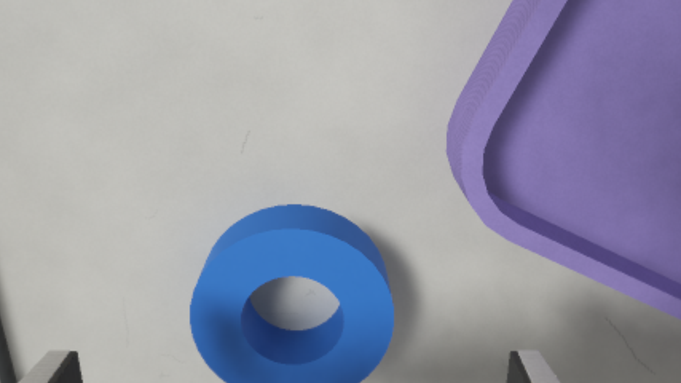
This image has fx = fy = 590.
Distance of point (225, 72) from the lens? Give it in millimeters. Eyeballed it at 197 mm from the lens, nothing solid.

175

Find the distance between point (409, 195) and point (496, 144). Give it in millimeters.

32

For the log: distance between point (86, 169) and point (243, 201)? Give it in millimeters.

49

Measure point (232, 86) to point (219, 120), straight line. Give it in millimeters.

11

